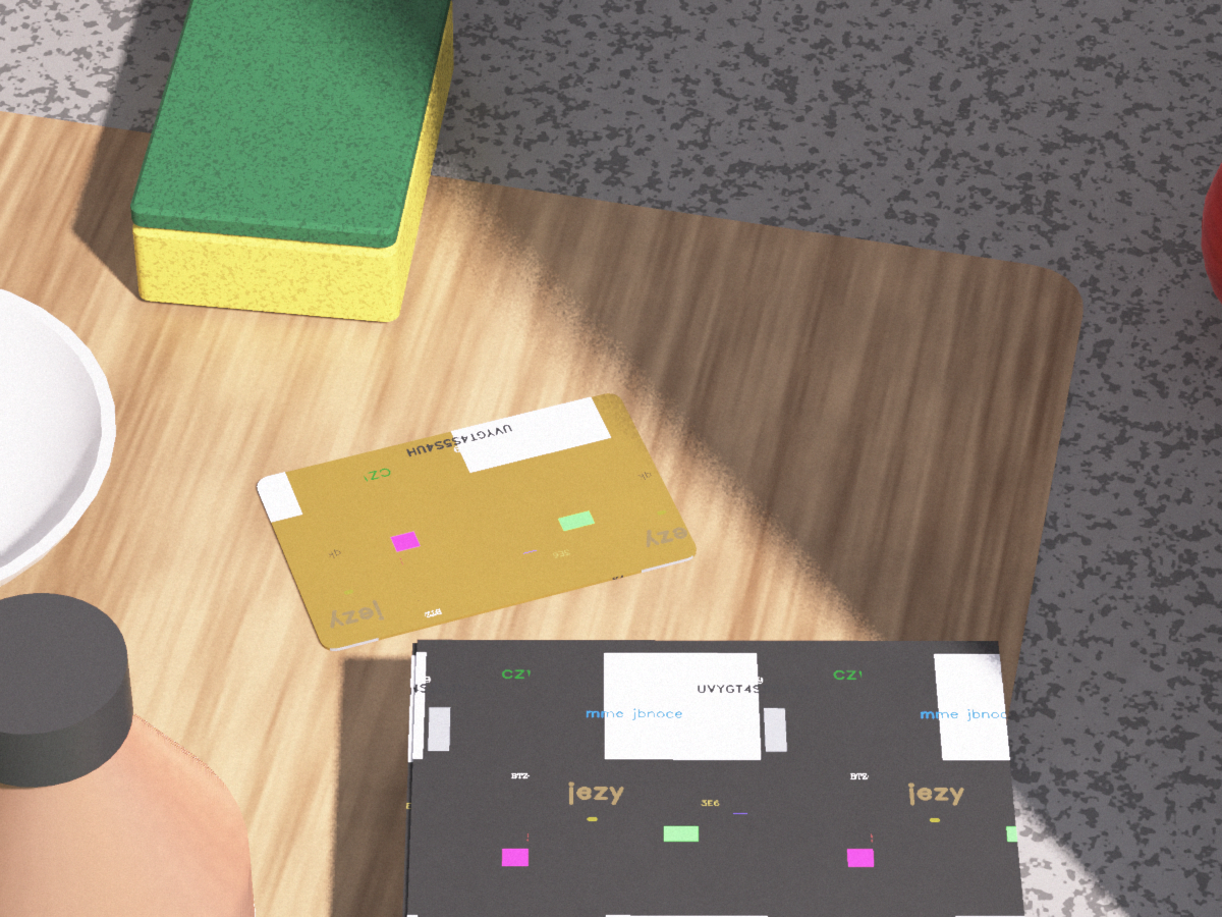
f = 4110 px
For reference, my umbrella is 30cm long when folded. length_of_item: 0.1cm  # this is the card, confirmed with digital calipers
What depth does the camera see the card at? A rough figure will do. 91cm
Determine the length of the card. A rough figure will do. About 9cm, going by the photo. Is 0.1cm a typo?
